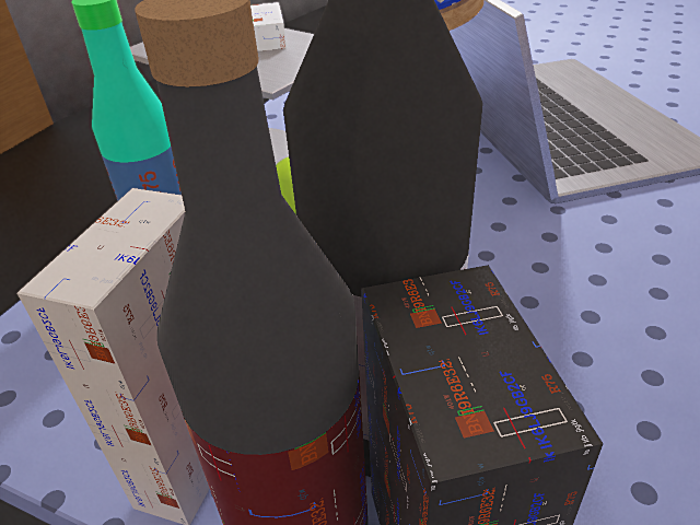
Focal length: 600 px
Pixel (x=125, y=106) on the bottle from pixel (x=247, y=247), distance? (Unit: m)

0.325 m

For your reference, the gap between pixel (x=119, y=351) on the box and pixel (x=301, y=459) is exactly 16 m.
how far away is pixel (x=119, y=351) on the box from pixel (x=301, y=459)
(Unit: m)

Roughly 0.099 m. The 16 m figure must have the wrong number or unit.

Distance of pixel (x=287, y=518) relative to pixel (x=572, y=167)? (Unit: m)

0.506 m

